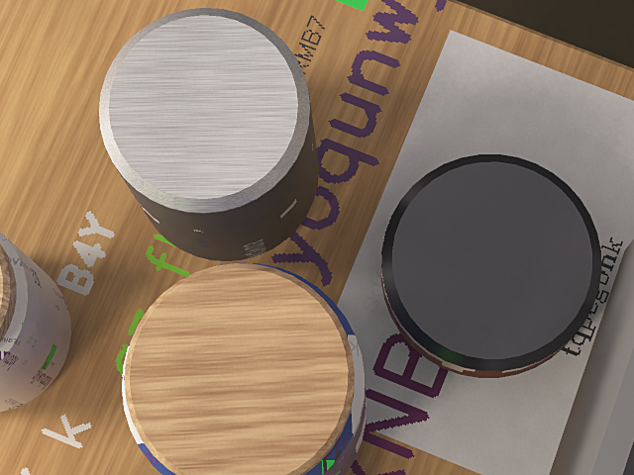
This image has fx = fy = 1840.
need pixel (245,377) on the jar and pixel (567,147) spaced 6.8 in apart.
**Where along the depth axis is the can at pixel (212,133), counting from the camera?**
25.2 in

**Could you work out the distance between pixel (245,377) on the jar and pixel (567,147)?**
8.4 in

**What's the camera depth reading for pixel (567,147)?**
29.4 in

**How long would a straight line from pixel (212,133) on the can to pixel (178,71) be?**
1 in

